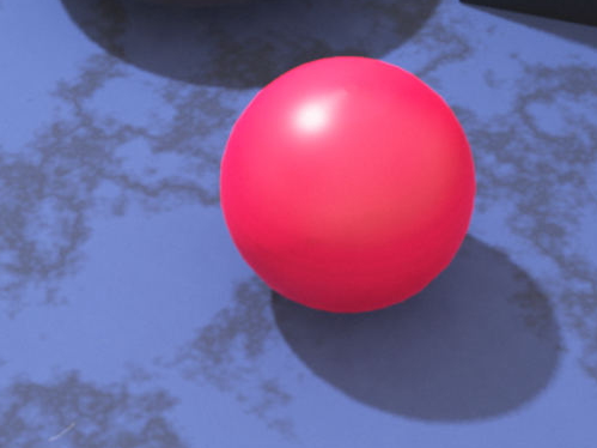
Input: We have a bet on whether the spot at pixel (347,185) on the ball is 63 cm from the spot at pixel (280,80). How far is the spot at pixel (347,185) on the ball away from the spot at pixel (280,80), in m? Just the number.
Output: 0.04
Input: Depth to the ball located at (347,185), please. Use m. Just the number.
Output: 0.409
